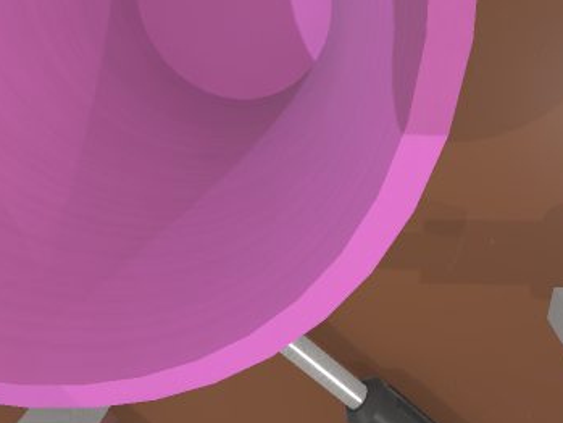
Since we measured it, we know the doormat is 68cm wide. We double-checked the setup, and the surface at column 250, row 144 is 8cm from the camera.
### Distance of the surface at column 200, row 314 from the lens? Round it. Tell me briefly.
Depth: 5cm.

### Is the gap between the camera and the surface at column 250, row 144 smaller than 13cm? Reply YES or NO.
YES

